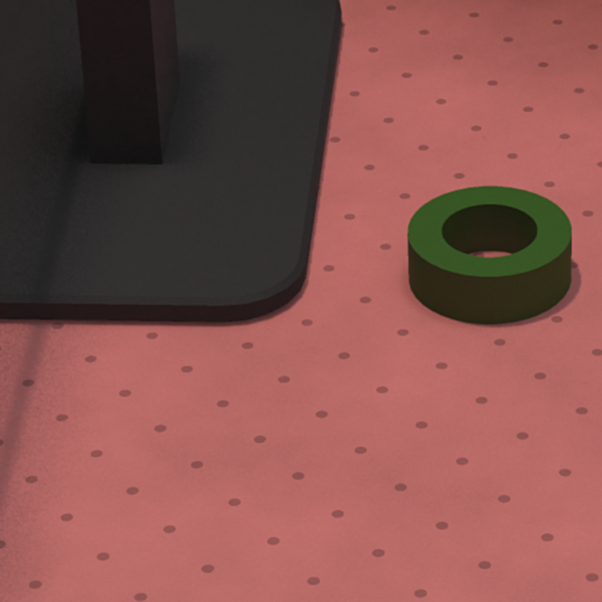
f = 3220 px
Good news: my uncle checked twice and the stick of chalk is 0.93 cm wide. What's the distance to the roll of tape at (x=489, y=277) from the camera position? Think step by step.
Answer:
Real size ≈ 5.4 cm
Opposite edges: (408, 255), (571, 255)
Size in the image = 571 − 408 = 163 px
Depth = focal length × real size / size in the image = 3220 × 5.4 / 163 = 106.7 cm
